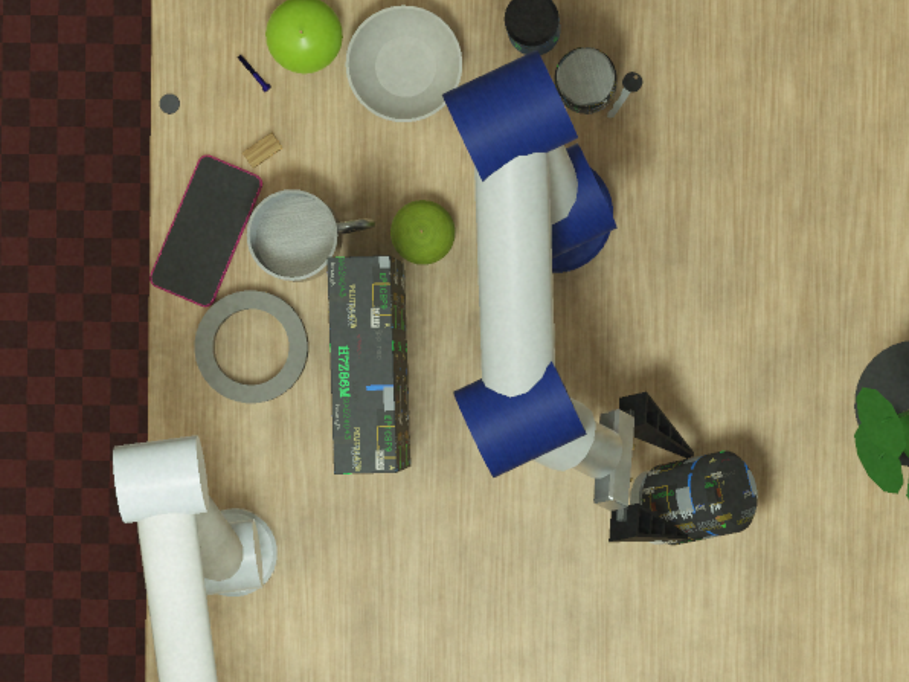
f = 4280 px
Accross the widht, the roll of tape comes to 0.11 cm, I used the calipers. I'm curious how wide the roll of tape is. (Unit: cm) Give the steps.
0.11 cm can't be right, so I'll go by the picture.
Depth ≈ 424.8 cm
Edge pixels: (195, 347), (307, 347)
Size in the image = 307 - 195 = 112 px
Physical size = depth · size in the image / focal length = 424.8 · 112 / 4280 = 11.1 cm
